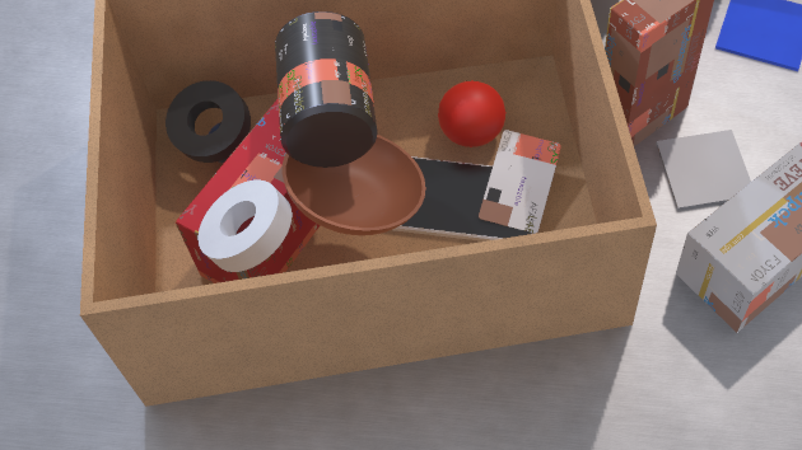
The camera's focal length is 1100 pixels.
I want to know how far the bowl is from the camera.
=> 89.5 centimeters
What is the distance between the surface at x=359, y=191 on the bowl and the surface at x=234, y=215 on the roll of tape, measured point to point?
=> 10.3 centimeters
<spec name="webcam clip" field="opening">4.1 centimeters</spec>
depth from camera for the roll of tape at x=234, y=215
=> 84.5 centimeters
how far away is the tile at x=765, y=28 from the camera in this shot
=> 110.4 centimeters
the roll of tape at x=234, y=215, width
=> 6.9 centimeters
